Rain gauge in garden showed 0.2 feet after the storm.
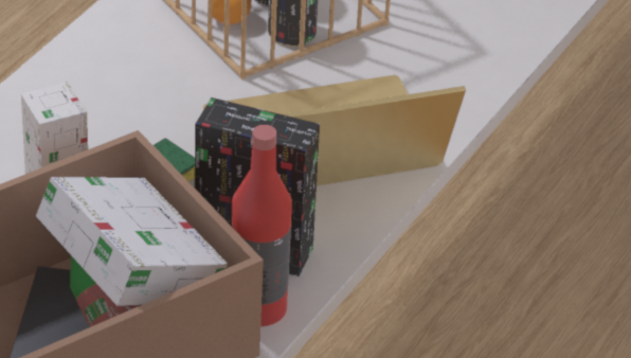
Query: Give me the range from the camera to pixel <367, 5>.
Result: About 11.9 feet
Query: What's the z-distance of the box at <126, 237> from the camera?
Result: About 9.6 feet
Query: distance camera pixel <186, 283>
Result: About 9.7 feet
